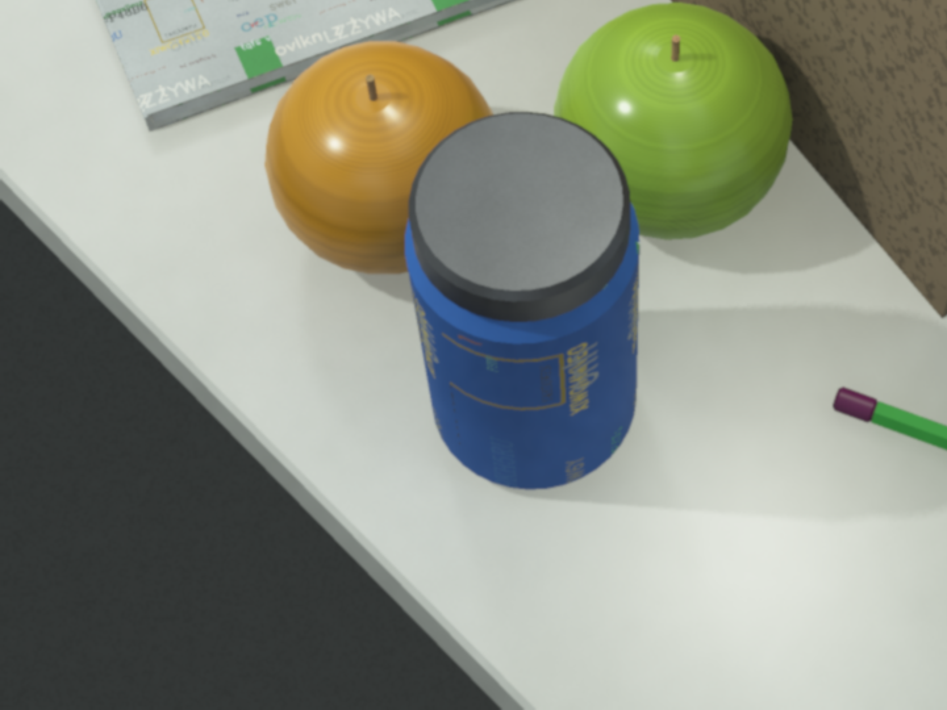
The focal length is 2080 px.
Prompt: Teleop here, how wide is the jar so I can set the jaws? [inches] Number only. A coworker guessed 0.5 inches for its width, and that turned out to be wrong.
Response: 2.3

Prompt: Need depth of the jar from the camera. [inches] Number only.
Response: 20.3

